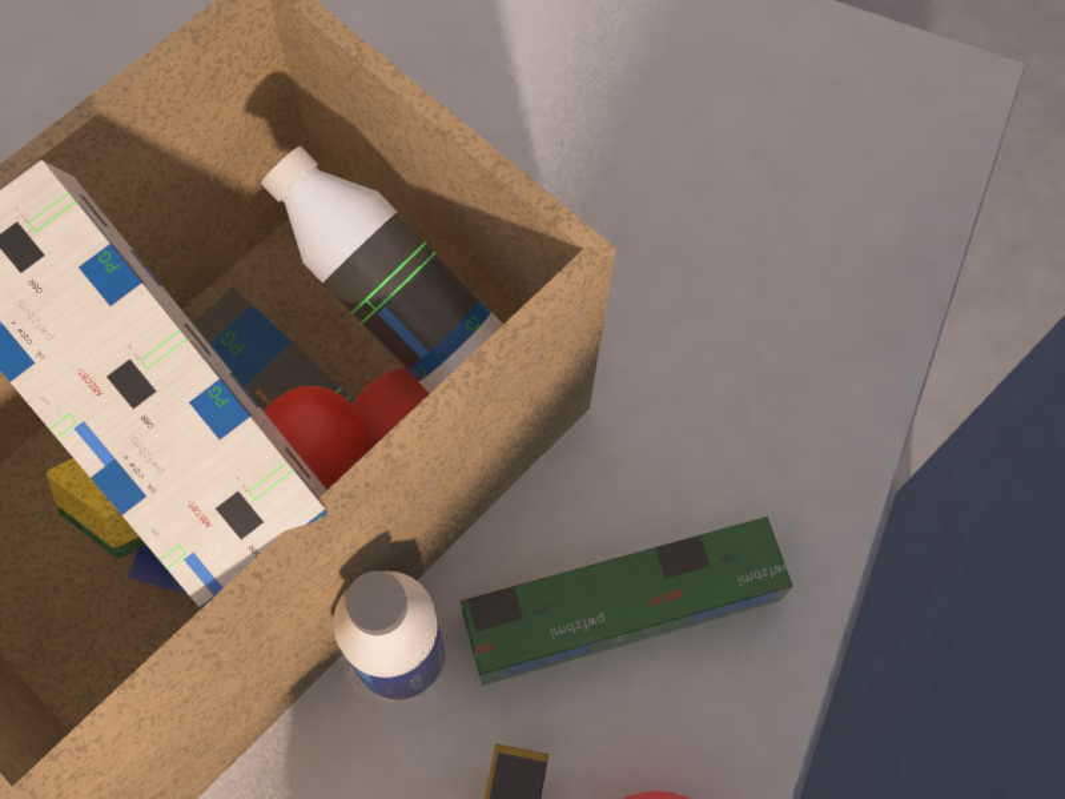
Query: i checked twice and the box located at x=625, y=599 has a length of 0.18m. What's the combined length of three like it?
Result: 0.54m
